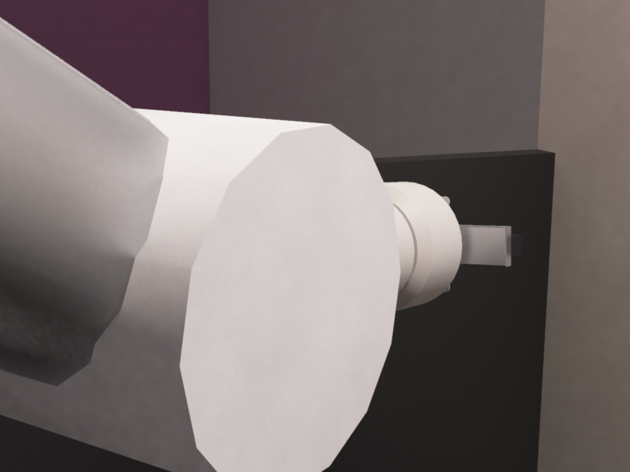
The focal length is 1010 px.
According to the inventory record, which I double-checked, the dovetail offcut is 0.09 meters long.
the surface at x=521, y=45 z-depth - 3.17 meters.
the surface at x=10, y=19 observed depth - 3.62 meters.
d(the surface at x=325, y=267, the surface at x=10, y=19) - 3.59 meters.
